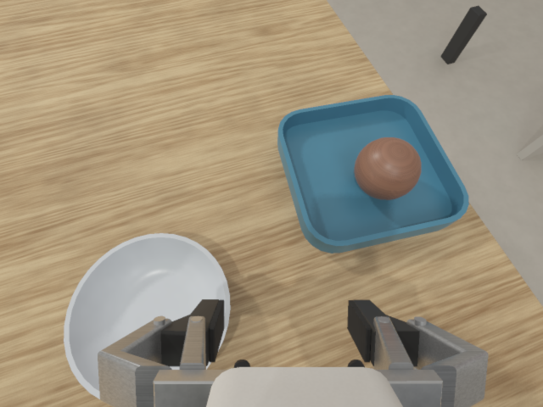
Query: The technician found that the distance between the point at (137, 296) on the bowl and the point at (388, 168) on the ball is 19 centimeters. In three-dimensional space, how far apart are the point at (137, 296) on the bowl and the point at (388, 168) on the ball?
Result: From what you told me, 19 centimeters.
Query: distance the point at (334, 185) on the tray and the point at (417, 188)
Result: I get 6.8 centimeters.
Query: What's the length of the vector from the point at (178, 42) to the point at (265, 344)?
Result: Straight line: 30.7 centimeters.
